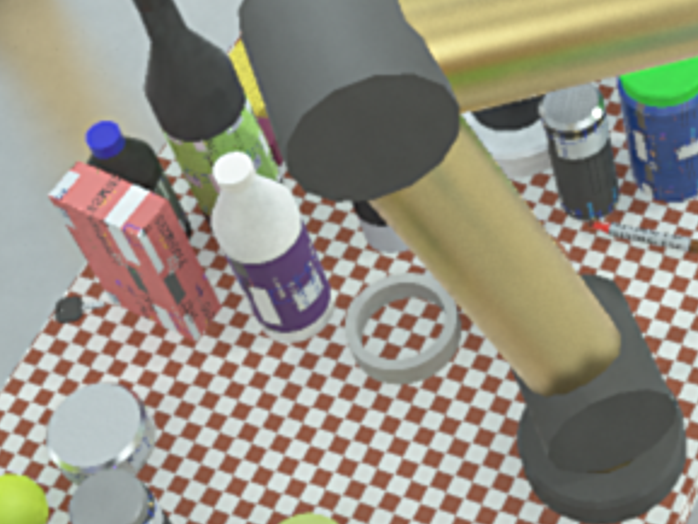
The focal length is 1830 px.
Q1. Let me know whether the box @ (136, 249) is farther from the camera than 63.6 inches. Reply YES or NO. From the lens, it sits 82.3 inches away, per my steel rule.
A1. YES

